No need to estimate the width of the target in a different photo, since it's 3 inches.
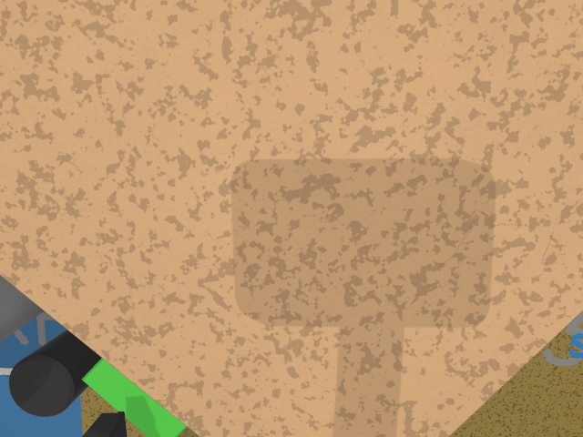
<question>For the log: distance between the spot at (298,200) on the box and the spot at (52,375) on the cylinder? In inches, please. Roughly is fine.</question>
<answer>~5 inches</answer>
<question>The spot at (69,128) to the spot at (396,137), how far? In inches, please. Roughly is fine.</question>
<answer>~3 inches</answer>
